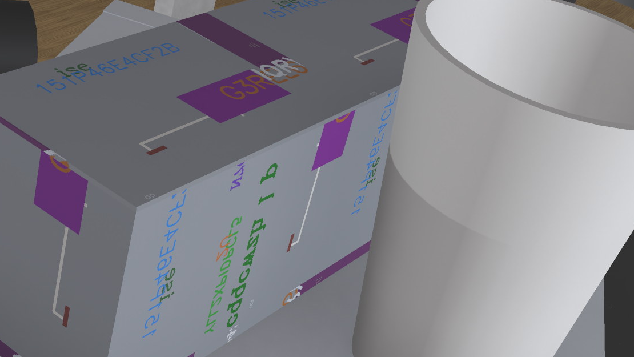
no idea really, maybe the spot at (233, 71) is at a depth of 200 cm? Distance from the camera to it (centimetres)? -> 35.3 cm
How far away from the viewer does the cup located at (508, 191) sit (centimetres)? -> 30 cm
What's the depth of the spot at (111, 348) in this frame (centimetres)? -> 30.1 cm
